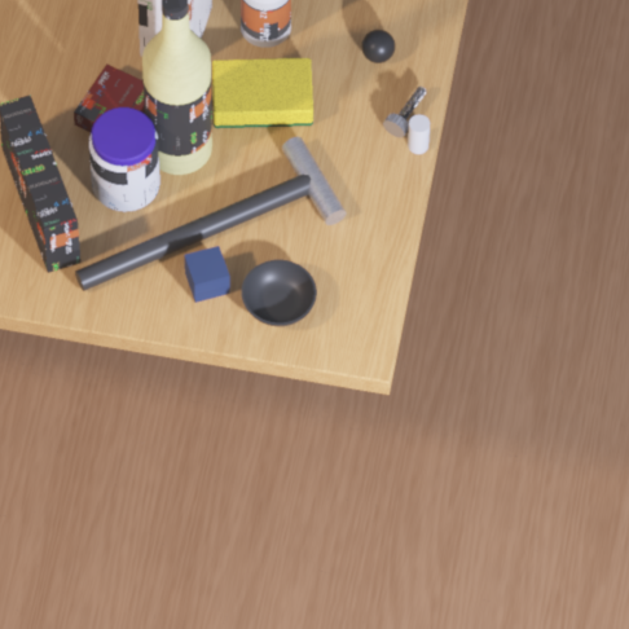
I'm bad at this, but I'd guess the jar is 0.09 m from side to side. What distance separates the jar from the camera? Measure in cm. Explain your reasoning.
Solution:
Physical size ≈ 7.6 cm
Opposite edges: (91, 160), (158, 157)
Size in pixels = √((158 − 91)² + (160 − 157)²) = 67 px
Focal length ≈ 4090 px
Depth = focal length × physical size ÷ size in pixels = 4090 × 7.6 ÷ 67 = 463.9 cm
